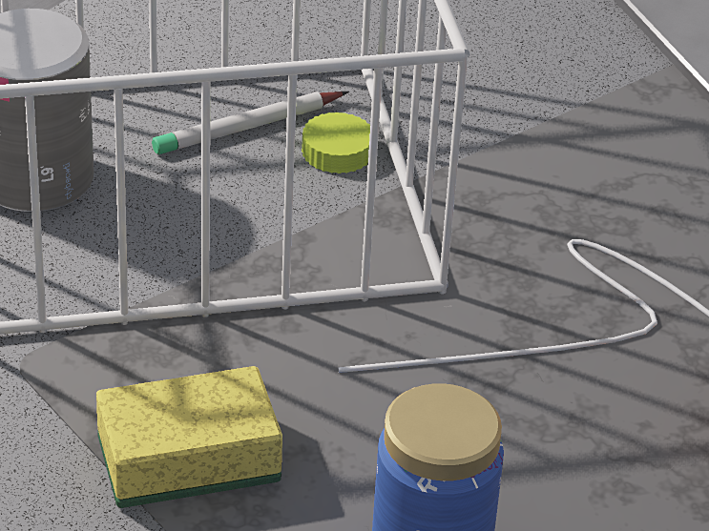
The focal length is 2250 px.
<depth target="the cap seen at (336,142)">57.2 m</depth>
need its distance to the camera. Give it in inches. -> Roughly 57.2 inches. The 57.2 m figure must have the wrong number or unit.
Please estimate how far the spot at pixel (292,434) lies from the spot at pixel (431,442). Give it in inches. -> 6.3 inches.
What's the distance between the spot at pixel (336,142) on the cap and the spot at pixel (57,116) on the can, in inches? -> 7.6 inches.
